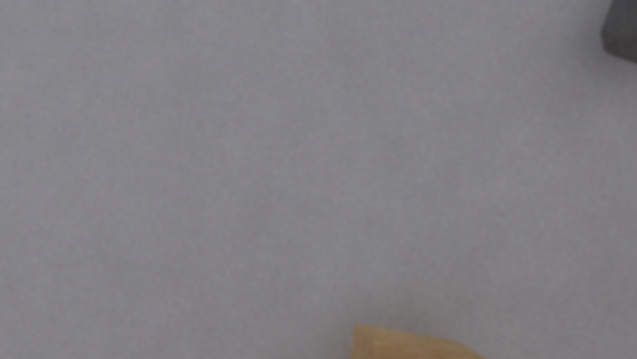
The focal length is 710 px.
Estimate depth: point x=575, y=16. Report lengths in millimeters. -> approx. 311 mm
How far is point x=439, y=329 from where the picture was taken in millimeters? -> approx. 299 mm
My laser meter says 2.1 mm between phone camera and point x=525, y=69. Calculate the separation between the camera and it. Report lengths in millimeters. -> 2.1 mm can't be right. It looks like about 308 mm.
